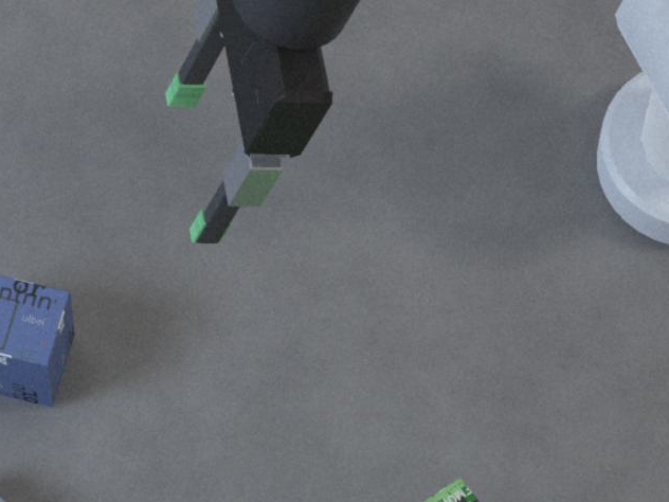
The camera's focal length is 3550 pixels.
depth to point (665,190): 2.08m
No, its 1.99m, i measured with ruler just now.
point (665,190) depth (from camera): 1.99m
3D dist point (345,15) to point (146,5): 0.48m
